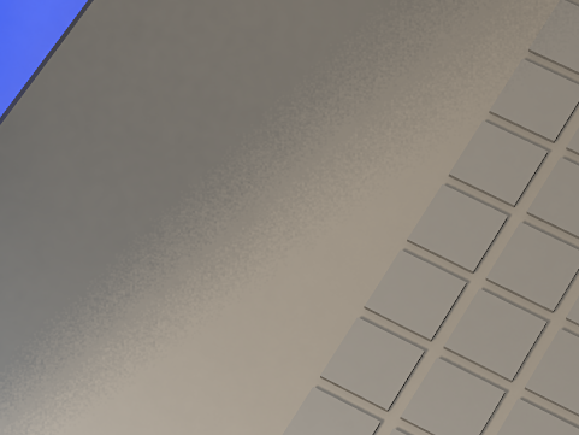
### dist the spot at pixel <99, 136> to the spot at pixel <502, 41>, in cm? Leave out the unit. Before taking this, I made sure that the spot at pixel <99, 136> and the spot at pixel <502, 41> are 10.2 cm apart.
10.2

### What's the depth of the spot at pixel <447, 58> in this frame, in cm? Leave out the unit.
60.7

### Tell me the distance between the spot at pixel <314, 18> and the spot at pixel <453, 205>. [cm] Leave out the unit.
6.3

